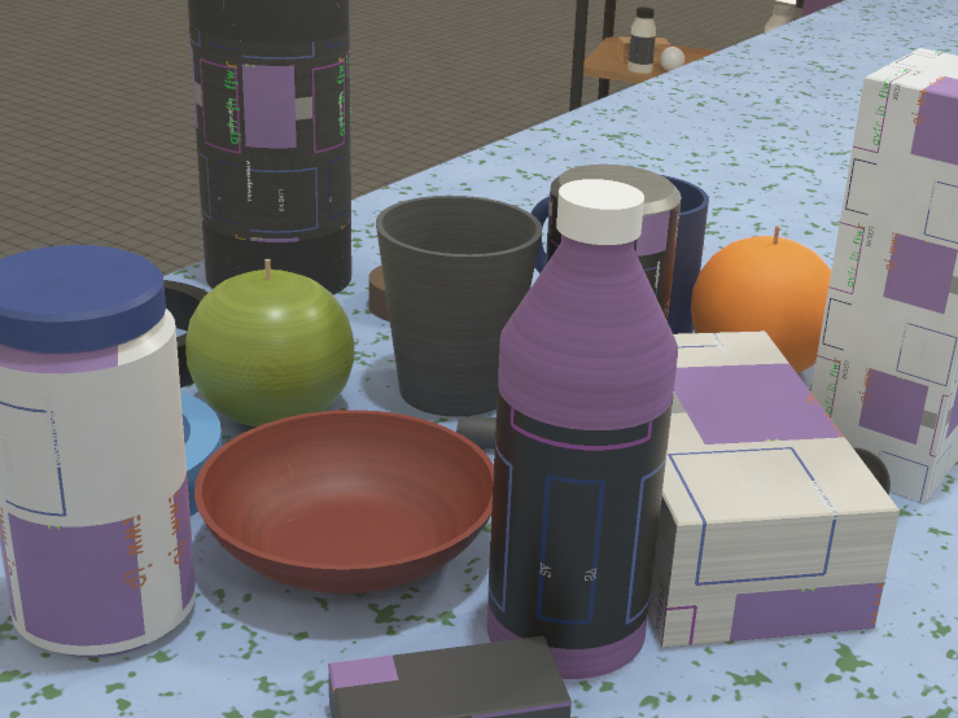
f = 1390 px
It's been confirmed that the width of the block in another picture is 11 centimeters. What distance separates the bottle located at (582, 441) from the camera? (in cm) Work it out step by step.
Physical size ≈ 6.4 cm
Edges: (497, 419), (668, 438)
Size in pixels = √((668 − 497)² + (438 − 419)²) = 172 px
Depth = focal length × physical size ÷ size in pixels = 1390 × 6.4 ÷ 172 = 51.7 cm
